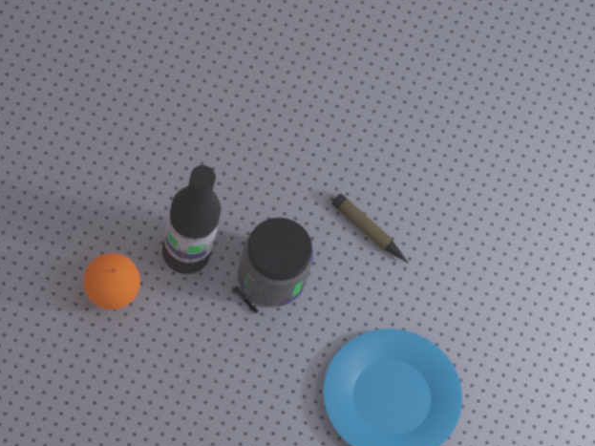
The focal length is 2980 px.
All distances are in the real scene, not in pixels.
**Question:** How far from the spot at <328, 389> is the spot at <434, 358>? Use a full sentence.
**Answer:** Measured point to point, the spot at <434, 358> and the spot at <328, 389> are 0.14 m apart.

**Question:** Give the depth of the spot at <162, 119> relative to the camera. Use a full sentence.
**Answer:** Seen from the camera, the spot at <162, 119> lies at a depth of 3.74 m.

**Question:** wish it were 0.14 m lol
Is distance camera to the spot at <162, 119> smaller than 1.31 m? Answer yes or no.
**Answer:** no

